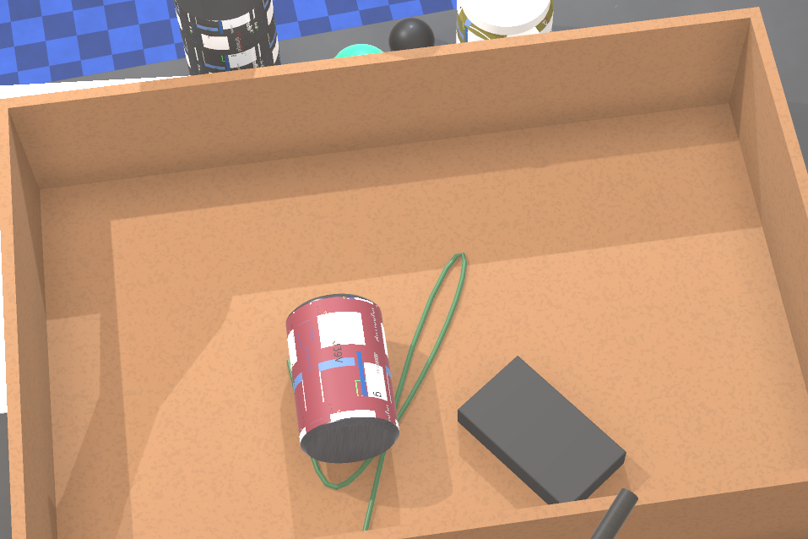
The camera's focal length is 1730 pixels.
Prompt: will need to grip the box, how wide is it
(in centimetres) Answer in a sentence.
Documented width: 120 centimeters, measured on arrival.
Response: That 120 centimeters doesn't fit this picture. I'd estimate 7 centimeters.

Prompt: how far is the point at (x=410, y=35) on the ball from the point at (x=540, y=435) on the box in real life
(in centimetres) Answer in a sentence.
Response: I get 38 centimeters.

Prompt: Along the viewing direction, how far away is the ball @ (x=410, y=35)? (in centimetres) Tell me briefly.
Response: Depth: 146 centimeters.

